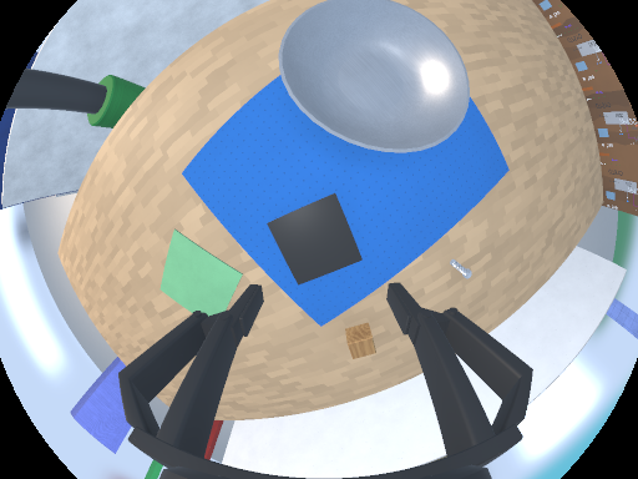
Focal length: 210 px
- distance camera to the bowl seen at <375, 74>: 17 cm
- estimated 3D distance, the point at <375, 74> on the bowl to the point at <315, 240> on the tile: 19 cm
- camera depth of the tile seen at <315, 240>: 22 cm
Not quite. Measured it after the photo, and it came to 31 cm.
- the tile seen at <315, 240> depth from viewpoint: 31 cm
